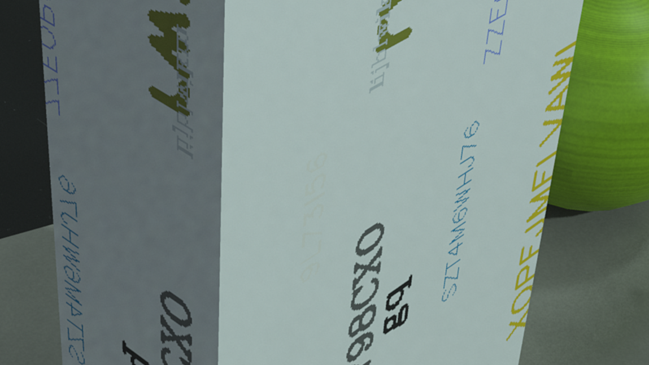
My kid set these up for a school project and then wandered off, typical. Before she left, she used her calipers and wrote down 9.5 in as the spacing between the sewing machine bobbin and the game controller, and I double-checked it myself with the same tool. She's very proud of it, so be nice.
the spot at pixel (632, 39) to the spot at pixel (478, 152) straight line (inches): 4.4
